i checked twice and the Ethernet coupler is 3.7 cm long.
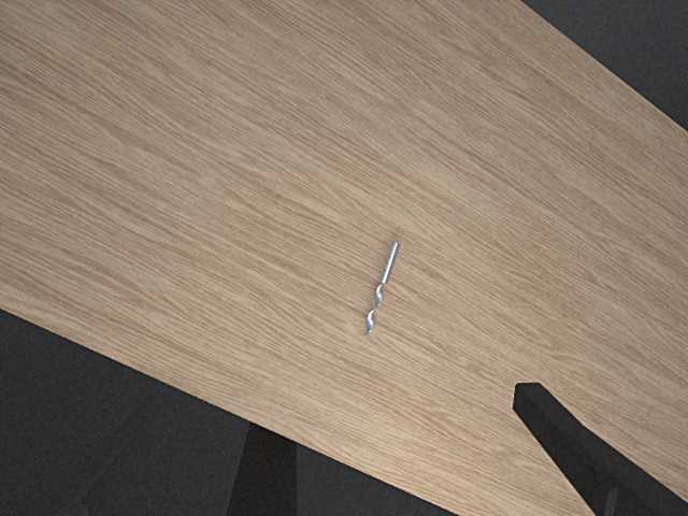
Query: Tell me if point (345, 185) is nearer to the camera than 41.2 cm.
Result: yep
